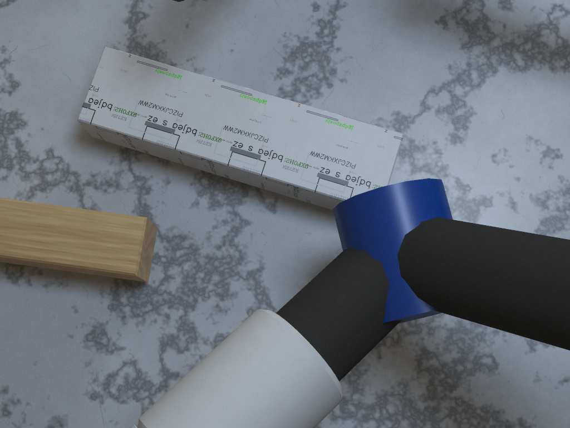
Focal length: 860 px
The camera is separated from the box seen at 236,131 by 49.4 centimeters.
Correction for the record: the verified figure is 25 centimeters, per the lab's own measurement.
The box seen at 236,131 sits 25 centimeters from the camera.
